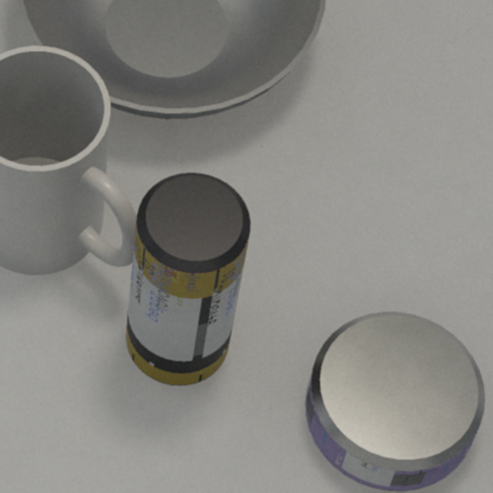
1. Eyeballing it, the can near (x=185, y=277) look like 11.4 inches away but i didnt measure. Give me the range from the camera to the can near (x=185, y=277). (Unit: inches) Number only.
40.4
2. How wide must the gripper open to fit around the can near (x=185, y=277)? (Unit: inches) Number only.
2
